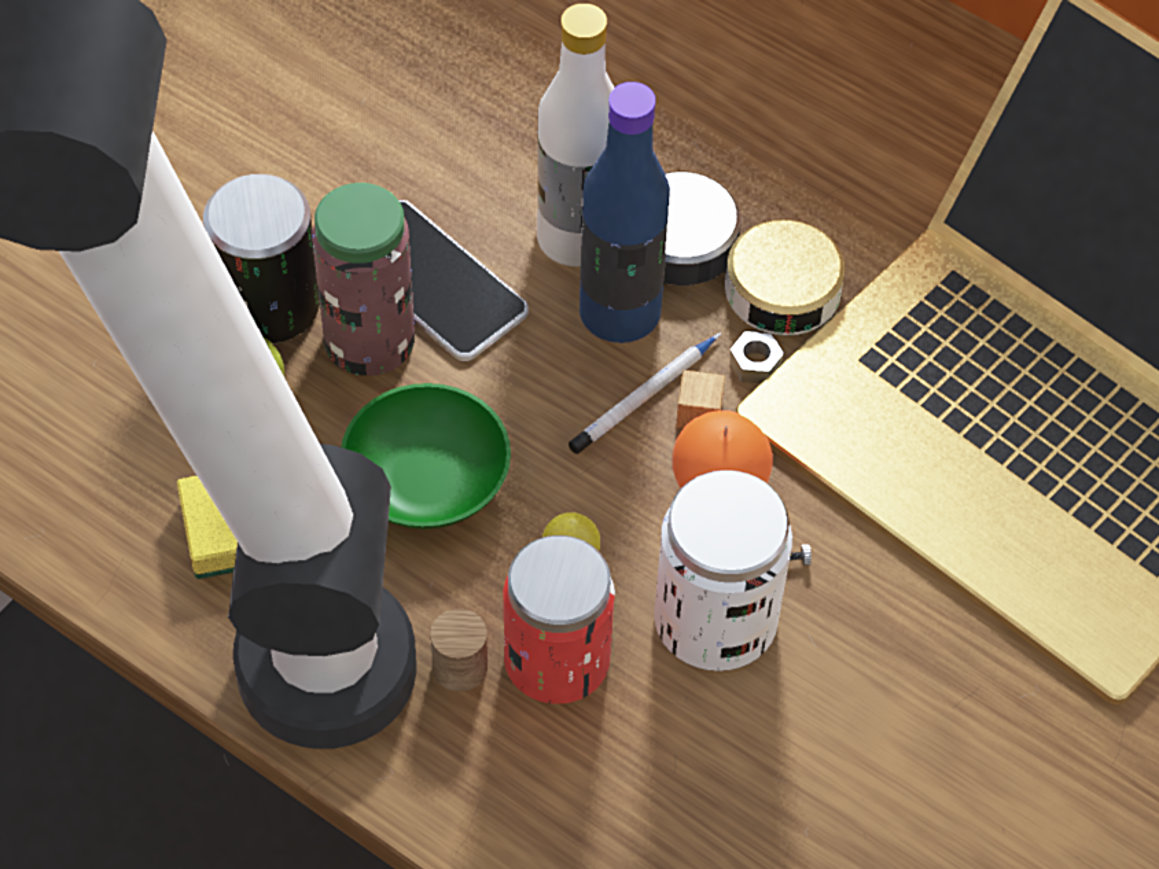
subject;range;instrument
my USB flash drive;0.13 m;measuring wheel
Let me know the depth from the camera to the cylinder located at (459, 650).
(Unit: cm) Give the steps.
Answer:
Actual size ≈ 3.6 cm
Edges: (431, 650), (486, 650)
Size in pixels = 486 − 431 = 55 px
Focal length ≈ 2540 px
Distance = focal length × actual size ÷ size in pixels = 2540 × 3.6 ÷ 55 = 166.3 cm
